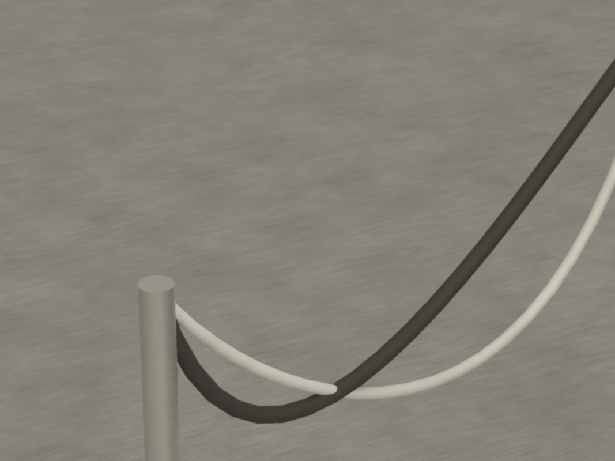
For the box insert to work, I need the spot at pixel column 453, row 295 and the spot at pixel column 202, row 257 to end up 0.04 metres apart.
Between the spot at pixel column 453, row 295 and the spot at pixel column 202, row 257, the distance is 0.7 metres.
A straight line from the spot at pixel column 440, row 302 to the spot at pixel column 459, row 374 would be 0.06 metres long.
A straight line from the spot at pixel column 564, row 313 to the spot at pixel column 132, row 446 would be 0.4 metres long.
